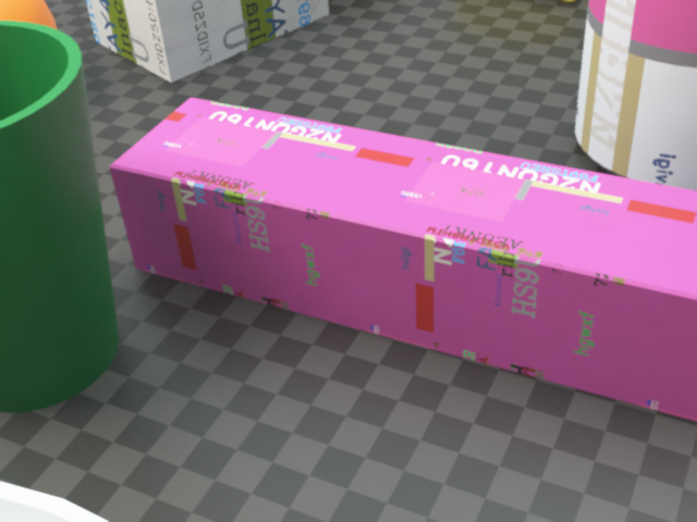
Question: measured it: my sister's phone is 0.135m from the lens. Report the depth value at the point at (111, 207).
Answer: It's about 0.328m away.

